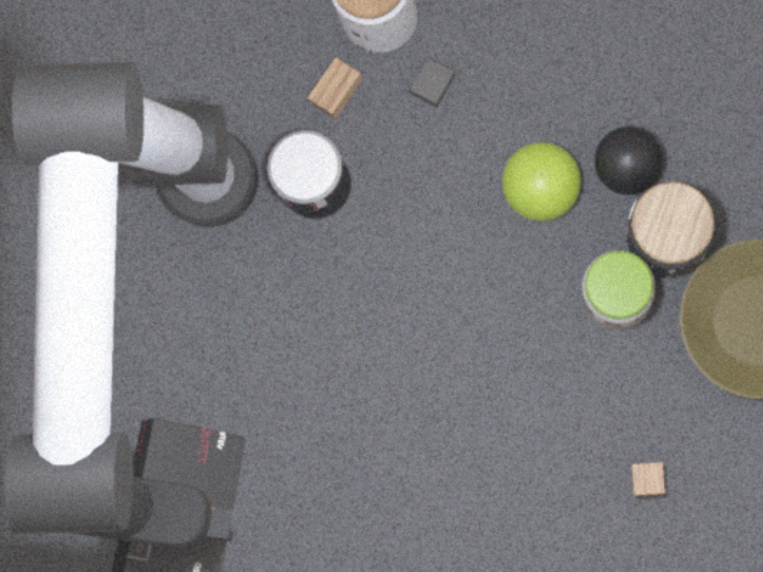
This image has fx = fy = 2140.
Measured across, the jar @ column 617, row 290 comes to 0.07 metres.
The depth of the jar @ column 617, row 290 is 2.13 metres.
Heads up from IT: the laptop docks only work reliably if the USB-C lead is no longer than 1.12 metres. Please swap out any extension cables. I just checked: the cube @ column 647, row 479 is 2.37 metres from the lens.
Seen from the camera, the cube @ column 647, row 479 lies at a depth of 2.37 metres.
